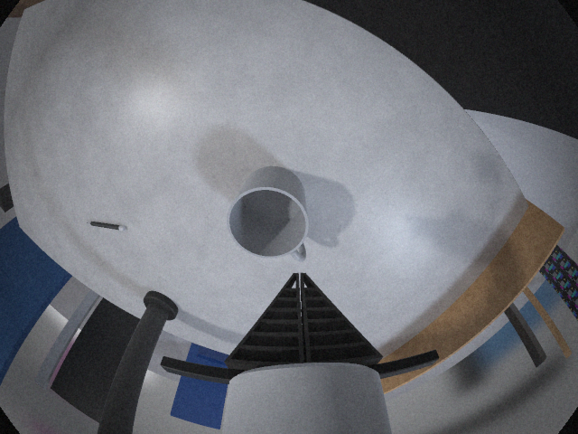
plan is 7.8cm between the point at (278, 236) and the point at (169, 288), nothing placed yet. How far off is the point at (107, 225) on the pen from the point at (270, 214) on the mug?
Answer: 33cm.
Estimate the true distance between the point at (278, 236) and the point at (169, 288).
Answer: 30cm.
